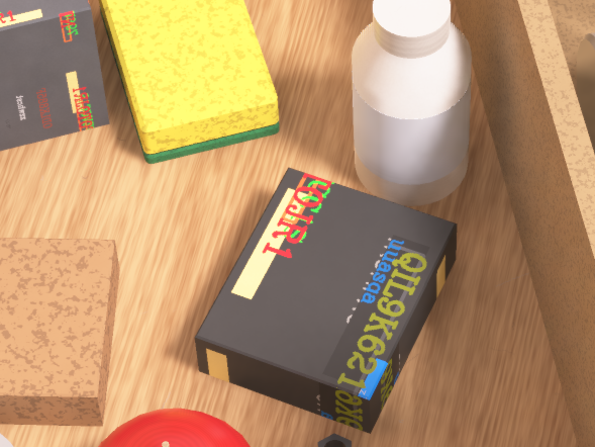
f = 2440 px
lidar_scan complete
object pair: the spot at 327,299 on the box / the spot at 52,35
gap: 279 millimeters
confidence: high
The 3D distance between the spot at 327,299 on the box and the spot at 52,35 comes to 279 millimeters.
